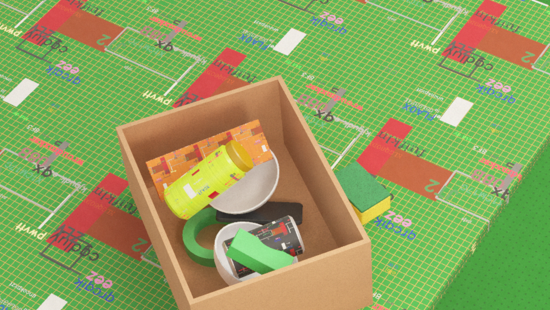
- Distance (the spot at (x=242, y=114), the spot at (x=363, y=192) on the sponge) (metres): 0.25
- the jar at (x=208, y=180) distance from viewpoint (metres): 2.29
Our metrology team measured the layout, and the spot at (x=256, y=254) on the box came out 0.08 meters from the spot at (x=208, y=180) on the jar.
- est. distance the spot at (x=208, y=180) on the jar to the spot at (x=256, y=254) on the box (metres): 0.08
